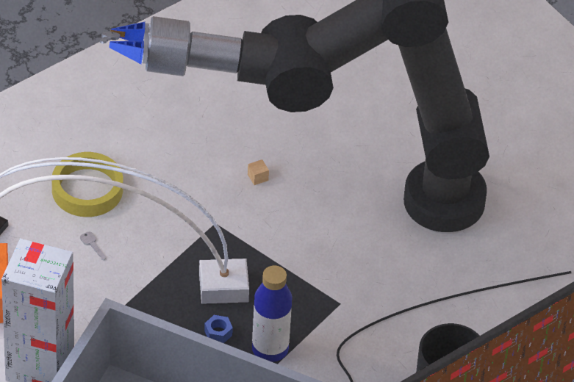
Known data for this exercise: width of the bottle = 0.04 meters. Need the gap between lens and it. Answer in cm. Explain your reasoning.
Actual size = 4.0 cm (given)
Endpoints: (253, 312), (290, 314)
Size in the image = sqrt((290 - 253)**2 + (314 - 312)**2) = 37 px
Focal length ~ 3320 px
Depth = focal length * actual size / size in the image = 3320 * 4.0 / 37 = 358.9 cm
